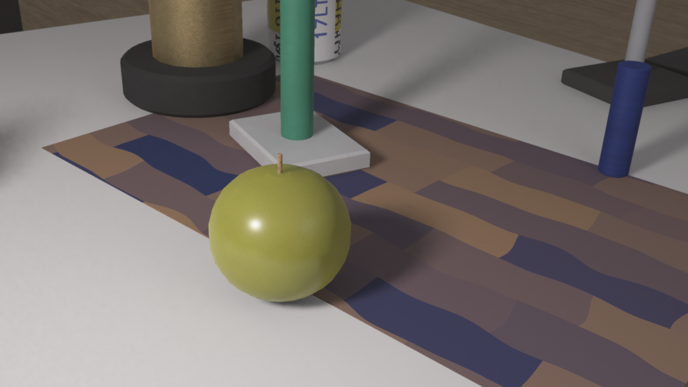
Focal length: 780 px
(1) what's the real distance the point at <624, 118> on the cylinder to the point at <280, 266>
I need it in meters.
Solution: About 0.29 m, straight-line.
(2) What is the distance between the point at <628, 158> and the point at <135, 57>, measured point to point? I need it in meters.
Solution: The distance is about 0.4 m.
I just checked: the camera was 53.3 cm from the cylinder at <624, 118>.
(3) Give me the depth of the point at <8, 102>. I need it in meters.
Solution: The camera is 0.648 m from the point at <8, 102>.
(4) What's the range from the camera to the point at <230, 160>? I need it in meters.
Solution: Depth: 0.558 m.
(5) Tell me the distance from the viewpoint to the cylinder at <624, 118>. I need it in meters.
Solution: The answer is 0.533 m.
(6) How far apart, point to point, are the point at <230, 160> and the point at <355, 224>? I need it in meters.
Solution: I get 0.125 m.
